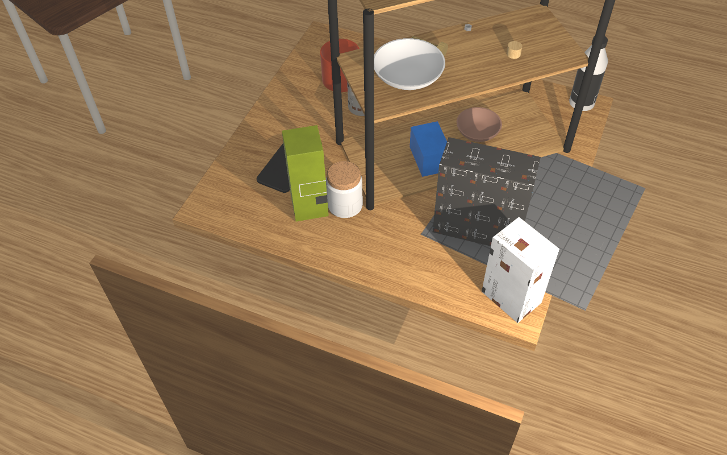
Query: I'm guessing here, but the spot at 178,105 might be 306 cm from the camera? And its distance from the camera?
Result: Around 277 cm.
